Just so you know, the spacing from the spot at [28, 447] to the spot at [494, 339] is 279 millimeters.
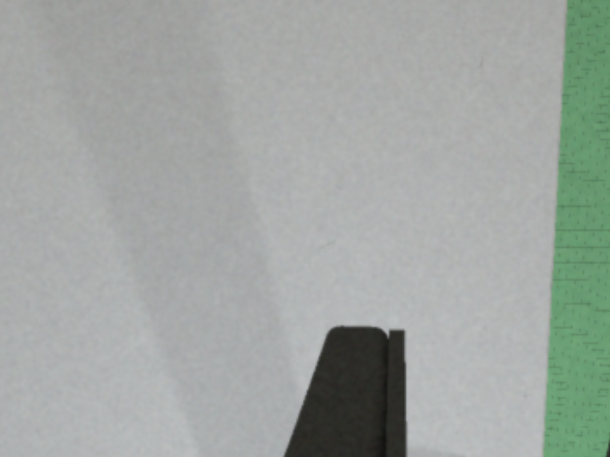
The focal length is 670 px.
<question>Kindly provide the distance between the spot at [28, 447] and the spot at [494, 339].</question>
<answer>279 millimeters</answer>
